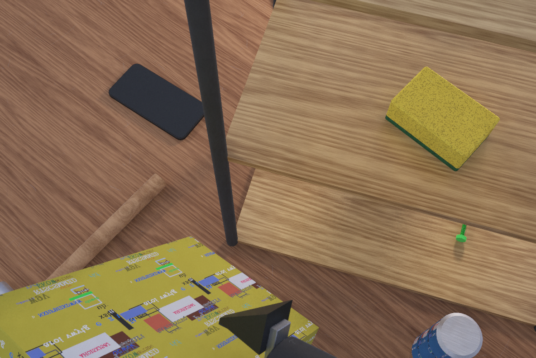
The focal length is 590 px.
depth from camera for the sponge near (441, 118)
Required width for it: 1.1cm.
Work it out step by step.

Real size ≈ 9.5 cm
Edges: (403, 88), (479, 146)
Apparent size = √((479 − 403)² + (146 − 88)²) = 96 px
Distance = focal length × real size / apparent size = 590 × 9.5 / 96 = 58.4 cm
